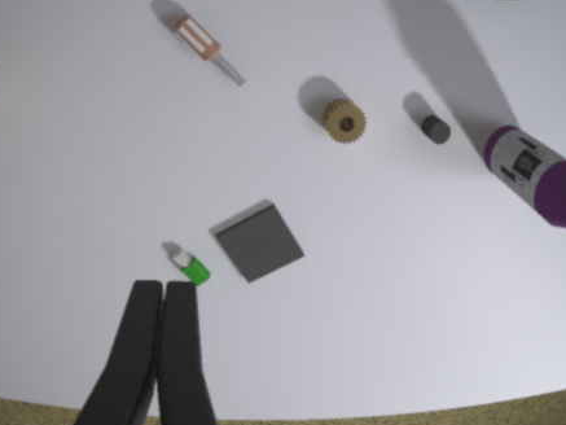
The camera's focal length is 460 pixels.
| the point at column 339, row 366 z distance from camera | 21.6 inches |
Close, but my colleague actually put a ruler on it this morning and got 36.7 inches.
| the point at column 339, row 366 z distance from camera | 36.7 inches |
